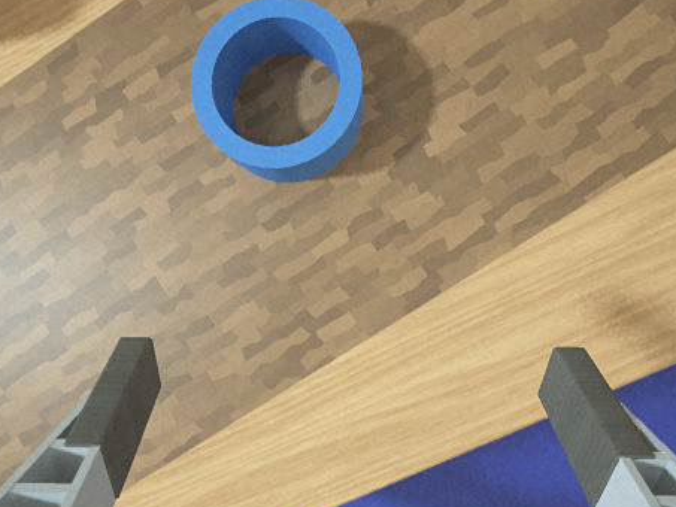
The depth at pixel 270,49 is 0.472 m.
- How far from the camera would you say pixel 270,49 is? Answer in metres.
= 0.472
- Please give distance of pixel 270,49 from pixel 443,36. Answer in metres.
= 0.159
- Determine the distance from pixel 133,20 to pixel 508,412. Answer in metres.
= 0.511
